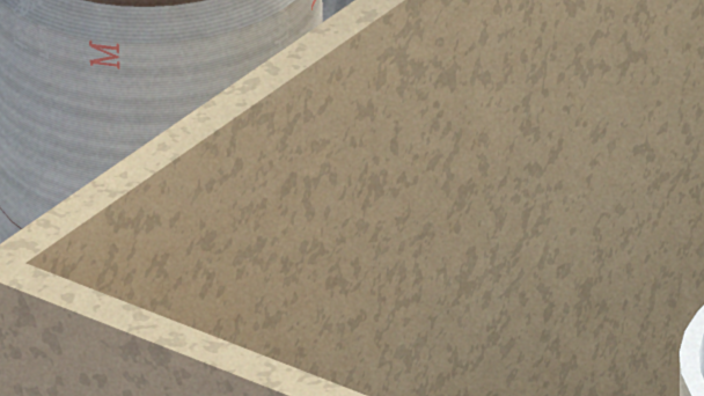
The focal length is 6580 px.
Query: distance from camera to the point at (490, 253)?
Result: about 109 cm
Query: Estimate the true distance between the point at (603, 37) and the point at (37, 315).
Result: about 16 cm
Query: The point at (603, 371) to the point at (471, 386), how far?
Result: about 4 cm
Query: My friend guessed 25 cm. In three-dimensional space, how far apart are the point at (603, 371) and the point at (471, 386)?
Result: about 4 cm
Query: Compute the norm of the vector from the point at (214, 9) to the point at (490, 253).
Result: about 15 cm
